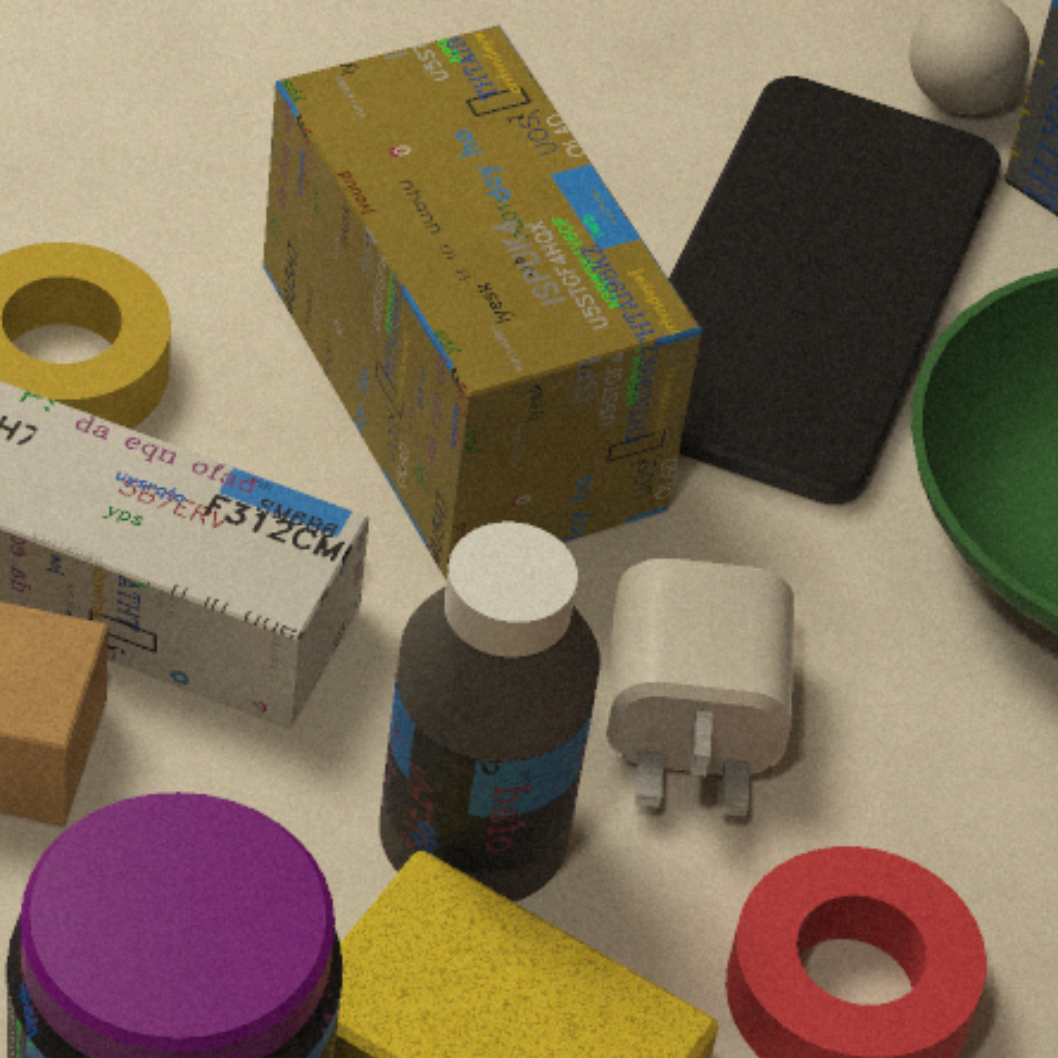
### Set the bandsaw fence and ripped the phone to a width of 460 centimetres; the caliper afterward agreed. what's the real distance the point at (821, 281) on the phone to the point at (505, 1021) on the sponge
28.1 centimetres

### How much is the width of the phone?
That 460 centimetres doesn't fit this picture. I'd estimate 7.5 centimetres.

